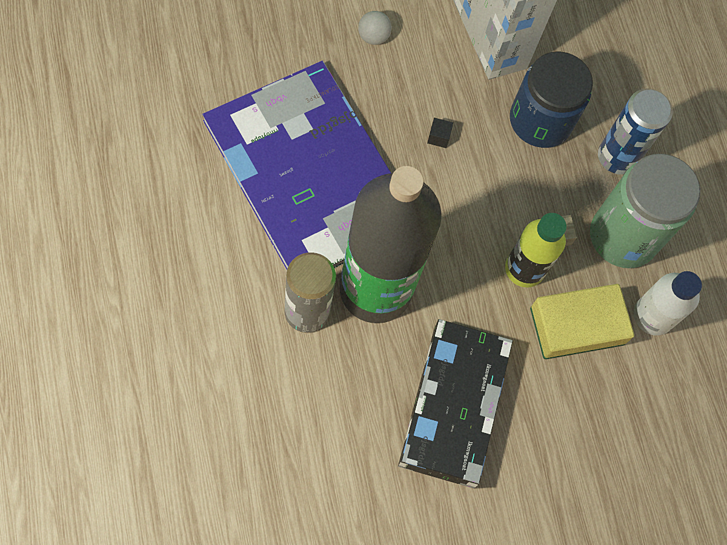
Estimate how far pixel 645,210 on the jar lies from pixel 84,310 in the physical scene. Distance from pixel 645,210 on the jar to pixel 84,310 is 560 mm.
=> 560 mm
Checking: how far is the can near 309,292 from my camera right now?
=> roughly 1017 mm
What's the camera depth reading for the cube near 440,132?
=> roughly 1189 mm
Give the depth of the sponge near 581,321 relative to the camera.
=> roughly 1118 mm
